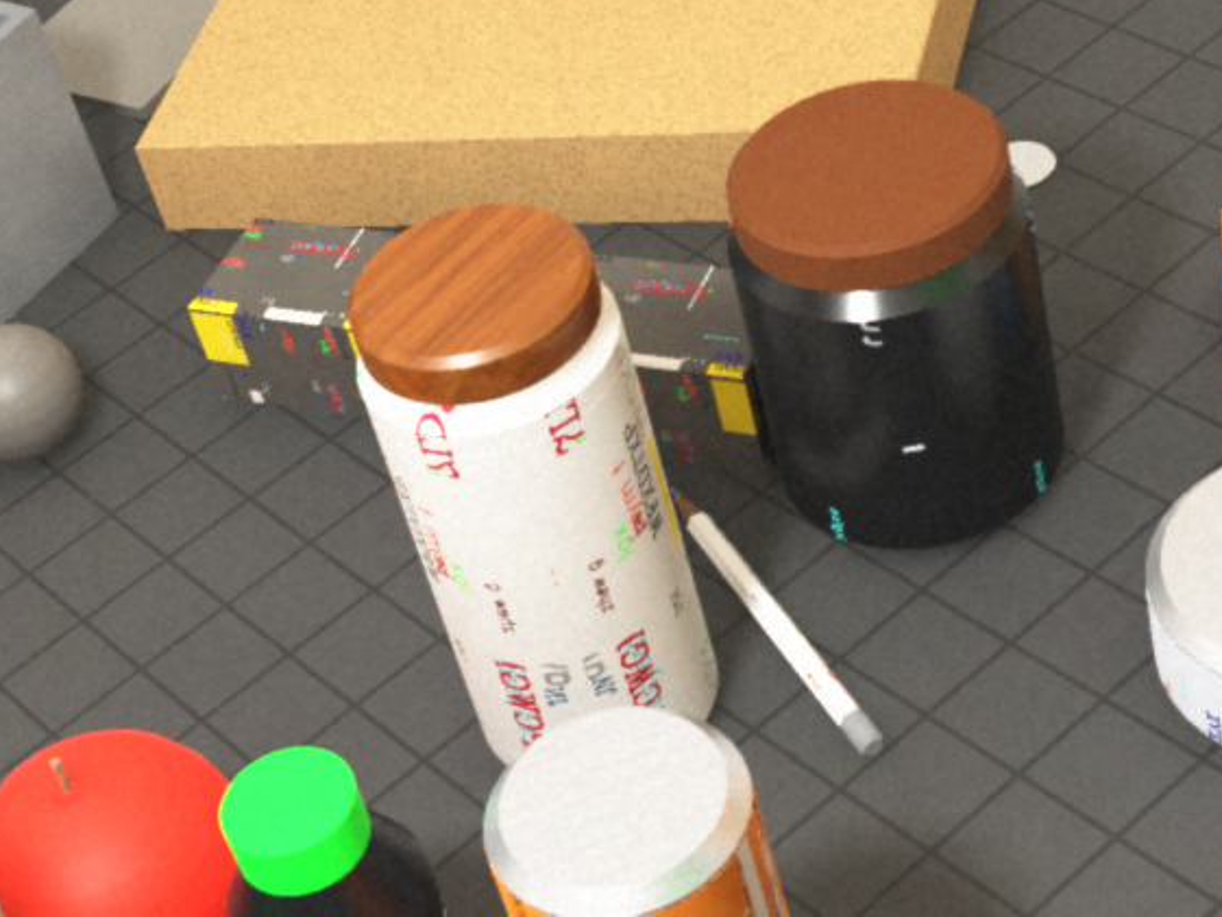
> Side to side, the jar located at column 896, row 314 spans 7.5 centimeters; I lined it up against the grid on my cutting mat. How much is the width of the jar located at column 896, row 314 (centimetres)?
7.5 centimeters.
